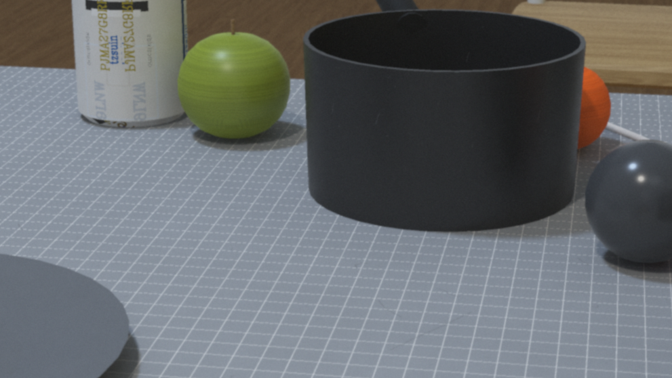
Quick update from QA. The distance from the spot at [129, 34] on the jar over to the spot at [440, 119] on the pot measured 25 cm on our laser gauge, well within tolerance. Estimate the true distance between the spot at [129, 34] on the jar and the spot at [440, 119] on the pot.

25 cm

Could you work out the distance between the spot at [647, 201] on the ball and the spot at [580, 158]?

18.9 cm

